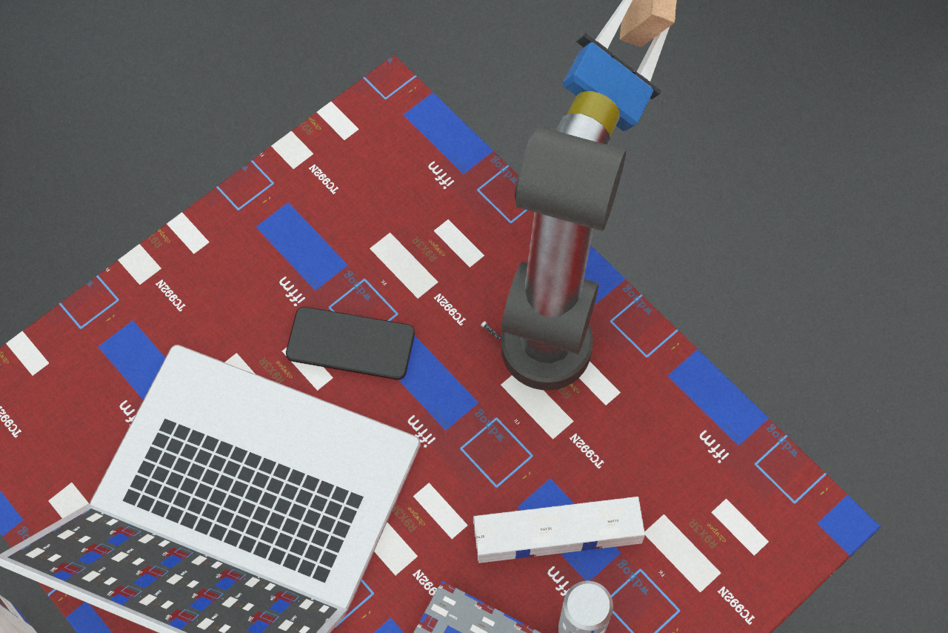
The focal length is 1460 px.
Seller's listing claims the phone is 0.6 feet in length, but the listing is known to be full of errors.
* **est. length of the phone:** 0.5 feet
